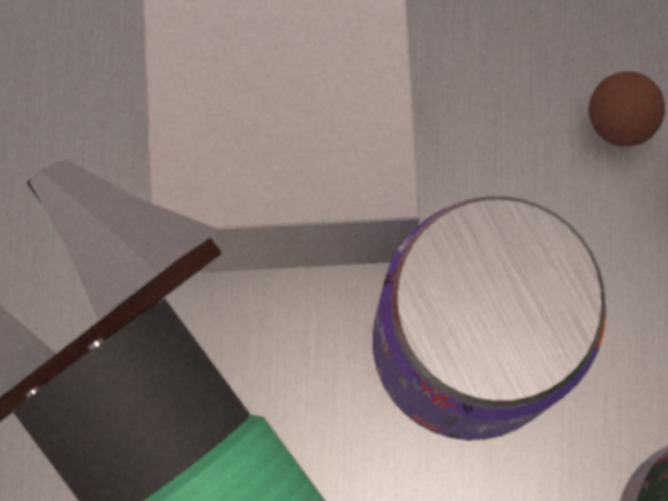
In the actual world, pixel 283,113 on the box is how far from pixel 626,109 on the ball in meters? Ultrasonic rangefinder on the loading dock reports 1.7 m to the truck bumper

about 0.155 m

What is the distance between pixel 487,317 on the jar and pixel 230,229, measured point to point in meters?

about 0.106 m

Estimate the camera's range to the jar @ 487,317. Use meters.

about 0.603 m

